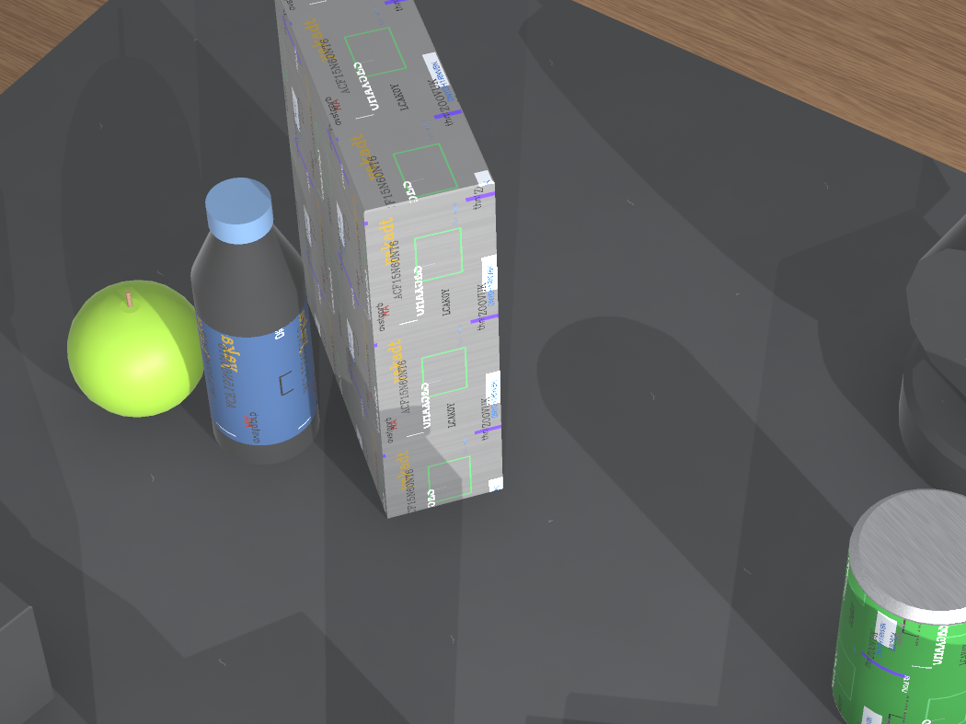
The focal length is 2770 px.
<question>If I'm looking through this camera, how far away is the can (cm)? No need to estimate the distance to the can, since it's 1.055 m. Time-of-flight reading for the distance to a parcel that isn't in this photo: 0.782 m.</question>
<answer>105.5</answer>
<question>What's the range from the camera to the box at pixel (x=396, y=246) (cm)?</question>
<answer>107.7</answer>
